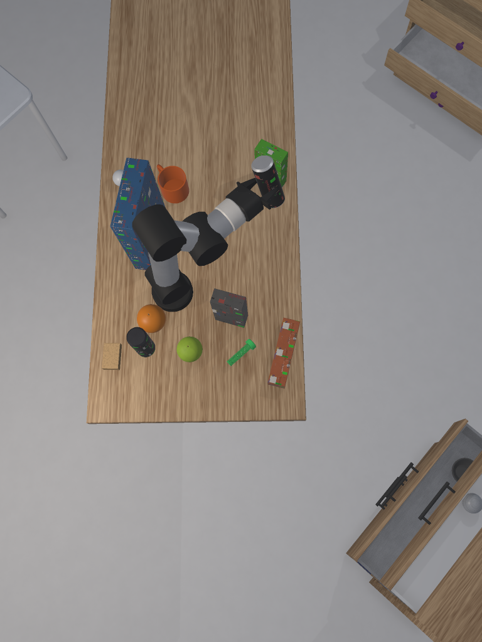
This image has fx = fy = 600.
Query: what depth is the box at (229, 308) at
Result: 1.53 meters
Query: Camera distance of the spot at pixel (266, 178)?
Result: 1.41 meters
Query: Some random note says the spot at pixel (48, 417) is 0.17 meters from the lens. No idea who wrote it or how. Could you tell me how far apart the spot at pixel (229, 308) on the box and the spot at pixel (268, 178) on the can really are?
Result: 0.34 meters
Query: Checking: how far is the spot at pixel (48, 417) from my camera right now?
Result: 2.46 meters
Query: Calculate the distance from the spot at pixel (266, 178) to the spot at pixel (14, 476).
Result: 1.67 meters
